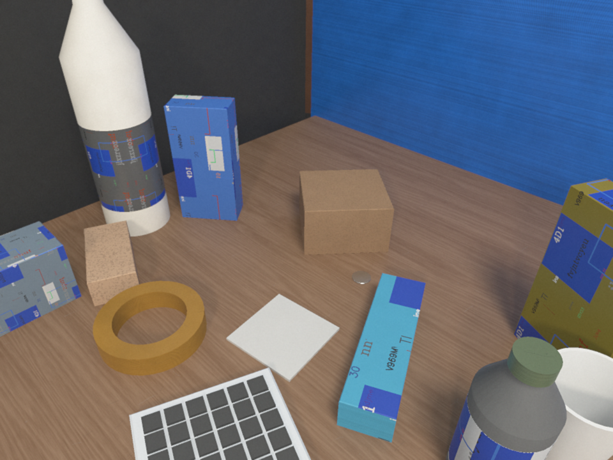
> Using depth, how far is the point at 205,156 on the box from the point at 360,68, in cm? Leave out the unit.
40.3
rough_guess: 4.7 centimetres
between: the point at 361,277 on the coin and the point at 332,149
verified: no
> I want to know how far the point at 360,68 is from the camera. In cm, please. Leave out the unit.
87.9
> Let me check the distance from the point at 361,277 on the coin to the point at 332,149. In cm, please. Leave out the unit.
36.7
